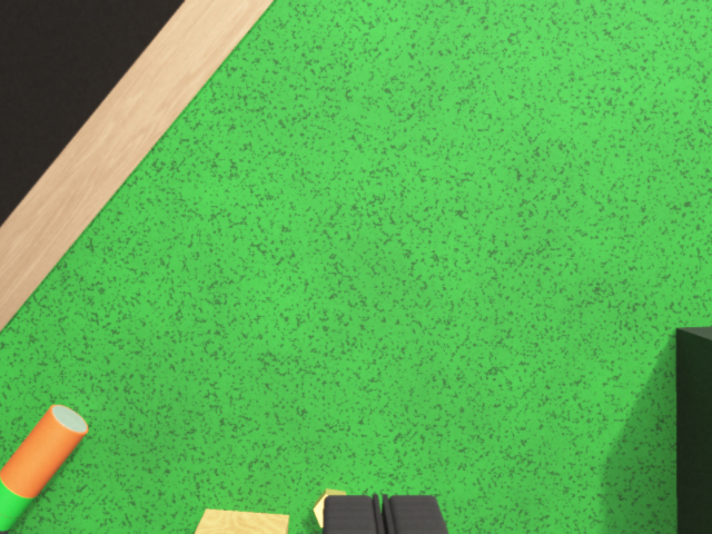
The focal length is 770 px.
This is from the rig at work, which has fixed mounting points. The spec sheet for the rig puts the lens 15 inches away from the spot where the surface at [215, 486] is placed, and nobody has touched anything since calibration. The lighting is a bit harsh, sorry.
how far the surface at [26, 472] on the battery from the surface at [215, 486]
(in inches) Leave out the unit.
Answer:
3.5
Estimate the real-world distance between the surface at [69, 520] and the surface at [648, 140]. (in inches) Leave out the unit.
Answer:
13.4
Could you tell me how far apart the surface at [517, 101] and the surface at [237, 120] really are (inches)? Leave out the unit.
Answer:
5.3
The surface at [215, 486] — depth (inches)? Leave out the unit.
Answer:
15
